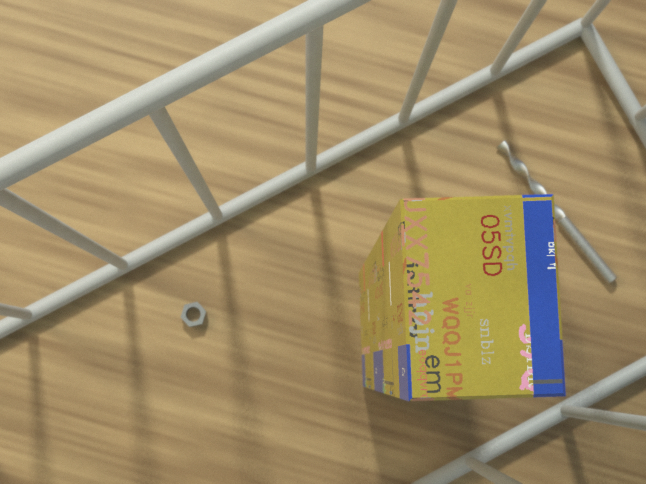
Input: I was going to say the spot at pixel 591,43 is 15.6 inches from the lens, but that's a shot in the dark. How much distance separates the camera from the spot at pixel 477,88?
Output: 17.8 inches
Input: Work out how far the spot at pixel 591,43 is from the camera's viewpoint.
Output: 17.8 inches
